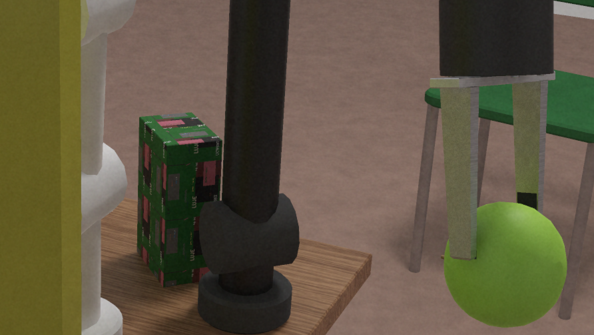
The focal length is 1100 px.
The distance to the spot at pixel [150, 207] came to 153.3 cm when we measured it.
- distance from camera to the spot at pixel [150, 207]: 153.3 cm
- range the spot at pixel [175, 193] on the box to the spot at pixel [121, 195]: 16.8 cm
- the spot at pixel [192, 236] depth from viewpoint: 150.9 cm
